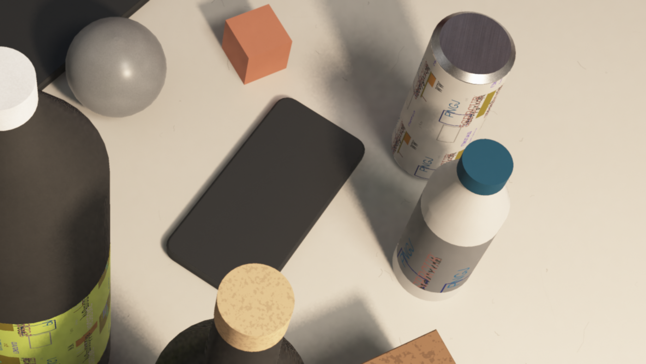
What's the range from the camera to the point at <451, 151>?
822 mm

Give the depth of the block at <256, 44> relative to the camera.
852 mm

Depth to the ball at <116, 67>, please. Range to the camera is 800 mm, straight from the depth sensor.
800 mm

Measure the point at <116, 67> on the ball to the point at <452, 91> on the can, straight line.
217 mm

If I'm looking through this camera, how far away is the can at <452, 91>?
764 mm

